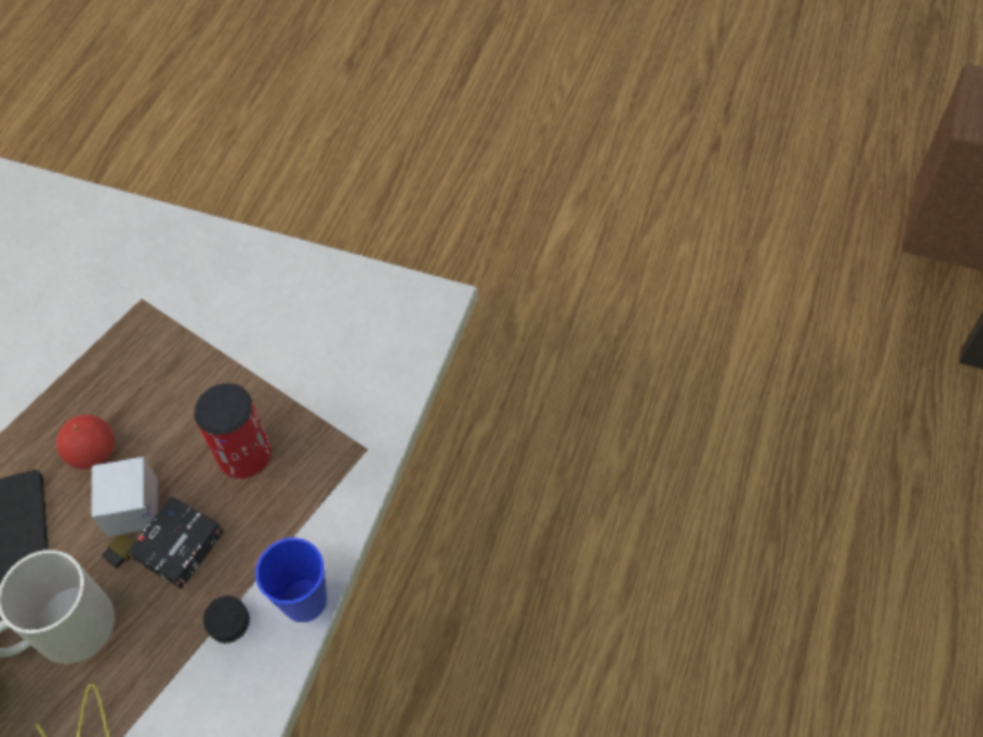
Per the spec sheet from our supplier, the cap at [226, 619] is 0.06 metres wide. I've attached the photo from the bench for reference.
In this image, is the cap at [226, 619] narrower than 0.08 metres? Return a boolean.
true
